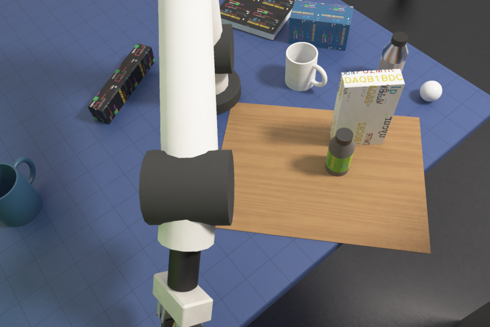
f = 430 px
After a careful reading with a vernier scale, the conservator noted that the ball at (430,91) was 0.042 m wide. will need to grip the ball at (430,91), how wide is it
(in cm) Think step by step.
Actual size = 4.2 cm (your figure)
So the width is 4.2 cm.
